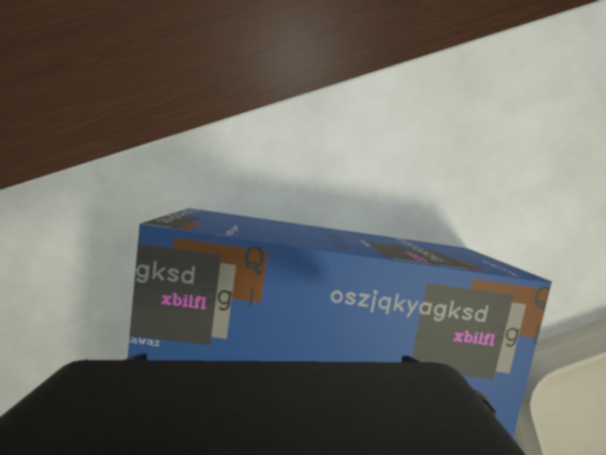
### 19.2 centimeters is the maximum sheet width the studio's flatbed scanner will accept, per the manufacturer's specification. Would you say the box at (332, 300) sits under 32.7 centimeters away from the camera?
yes

